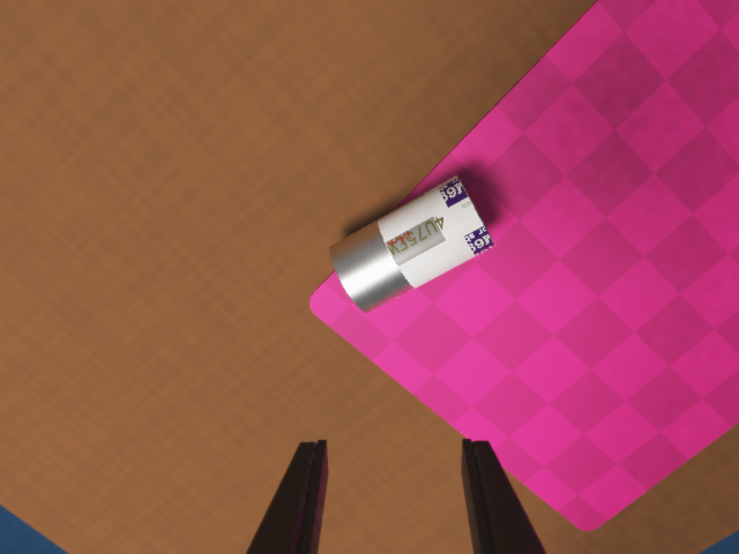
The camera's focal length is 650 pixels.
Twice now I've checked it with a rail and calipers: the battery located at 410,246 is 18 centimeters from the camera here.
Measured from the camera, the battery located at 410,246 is 18 centimeters away.
